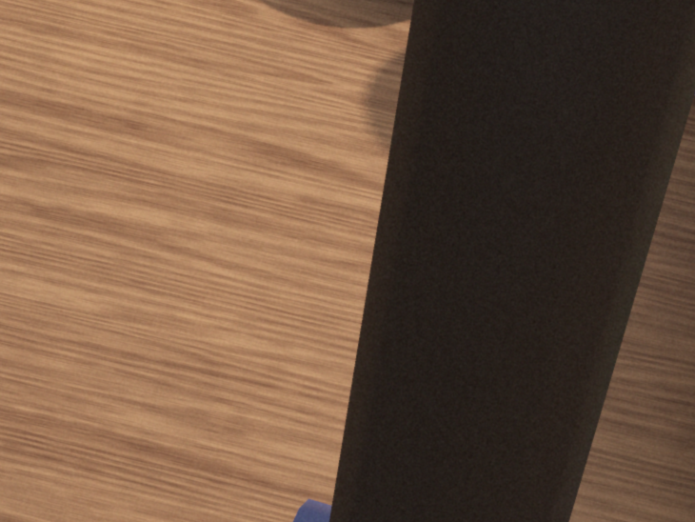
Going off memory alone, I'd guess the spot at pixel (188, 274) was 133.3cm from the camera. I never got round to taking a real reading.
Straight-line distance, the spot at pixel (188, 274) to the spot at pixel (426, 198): 44.3cm.
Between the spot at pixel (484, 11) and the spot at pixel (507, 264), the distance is 7.3cm.
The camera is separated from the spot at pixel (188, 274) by 96.1cm.
